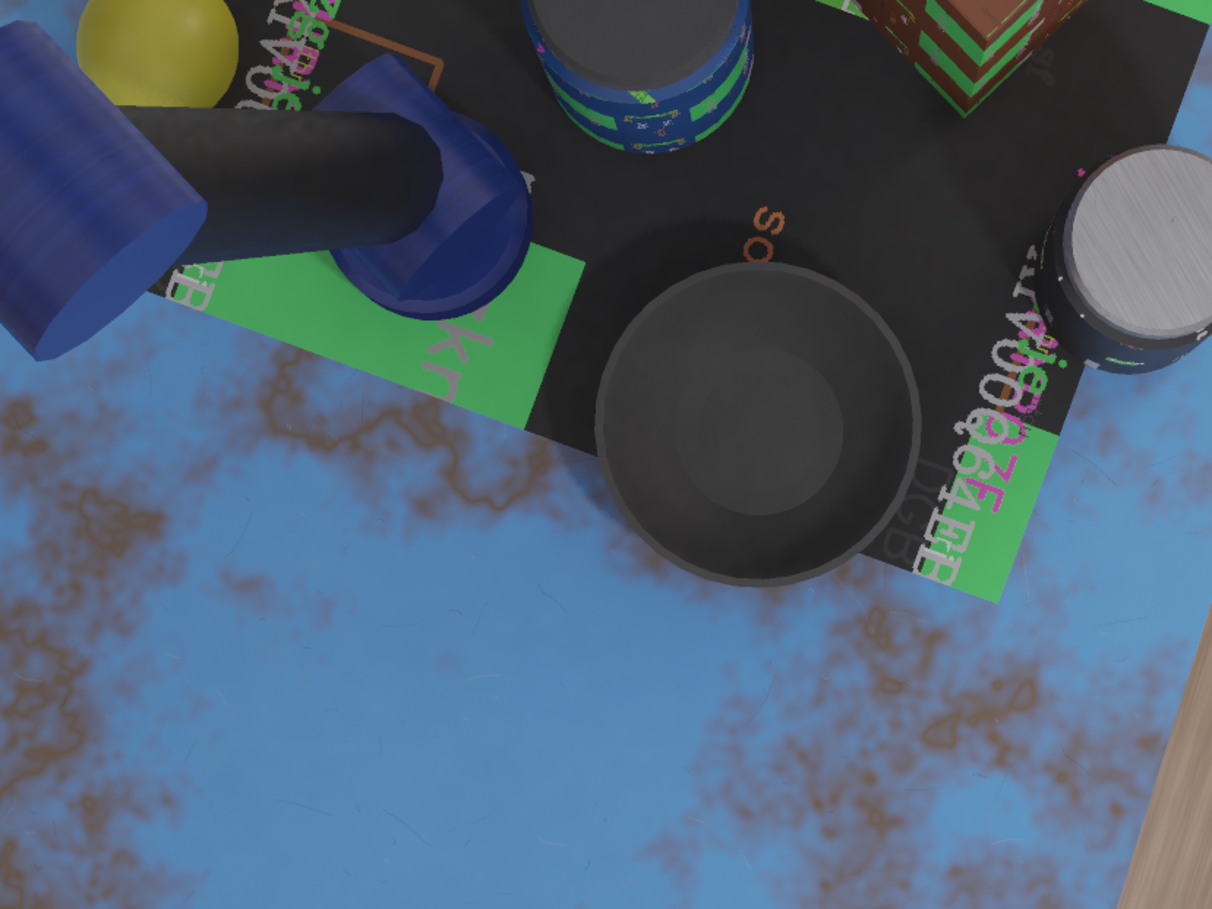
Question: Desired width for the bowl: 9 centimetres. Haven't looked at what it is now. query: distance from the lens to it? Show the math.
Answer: Physical span ≈ 11.4 cm
Endpoints: (643, 309), (873, 539)
Span in pixels = √((873 - 643)² + (539 - 309)²) = 325 px
Focal length ≈ 3590 px
Distance = focal length · physical span / span in pixels = 3590 · 11.4 / 325 = 125.9 cm
